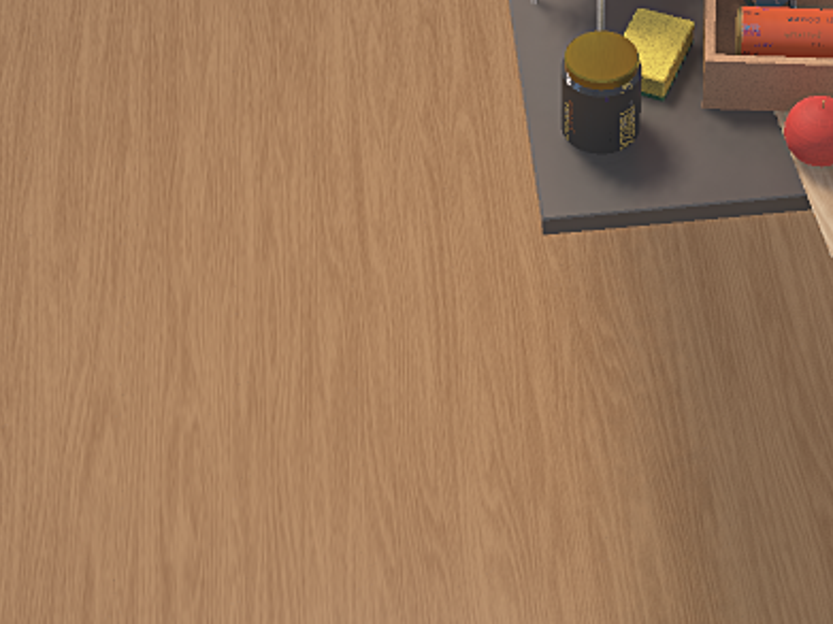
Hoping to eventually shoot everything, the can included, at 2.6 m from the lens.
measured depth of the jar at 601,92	2.2 m
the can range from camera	2.3 m
